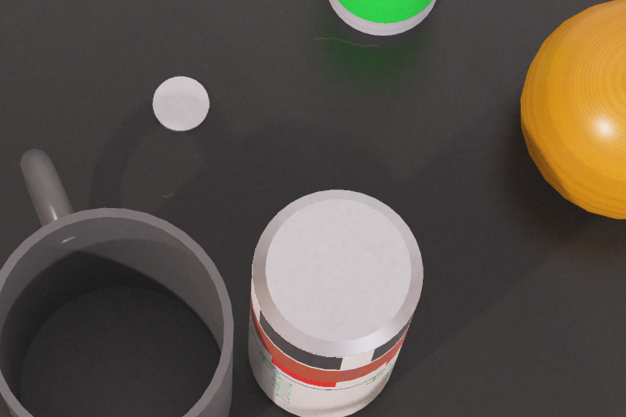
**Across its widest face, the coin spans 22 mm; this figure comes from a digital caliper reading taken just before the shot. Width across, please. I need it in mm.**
22 millimeters

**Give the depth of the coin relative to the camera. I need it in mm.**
970 millimeters

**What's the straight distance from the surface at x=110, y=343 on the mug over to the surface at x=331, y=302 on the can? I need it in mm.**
158 millimeters

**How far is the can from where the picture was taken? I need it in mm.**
812 millimeters

